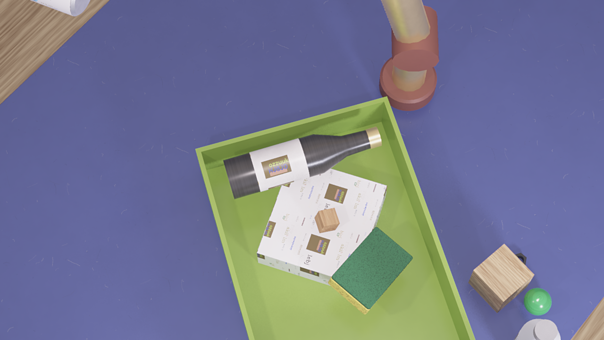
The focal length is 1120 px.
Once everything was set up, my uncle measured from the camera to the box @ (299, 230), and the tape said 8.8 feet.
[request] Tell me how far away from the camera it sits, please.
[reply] It's 8.8 feet away.
